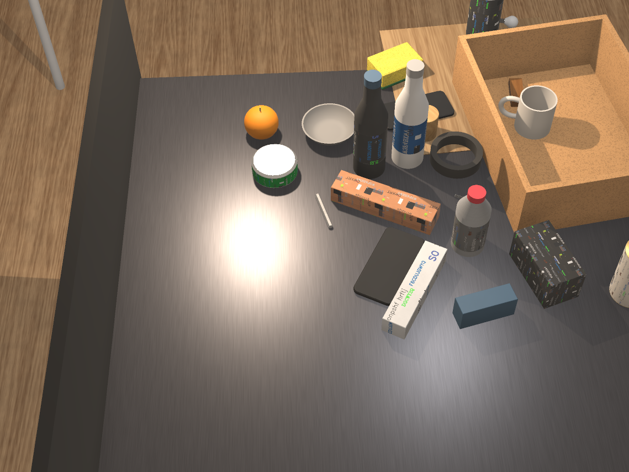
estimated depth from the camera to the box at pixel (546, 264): 1.56 metres
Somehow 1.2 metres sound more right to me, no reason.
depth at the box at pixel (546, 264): 1.56 metres
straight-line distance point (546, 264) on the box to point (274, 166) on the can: 0.52 metres
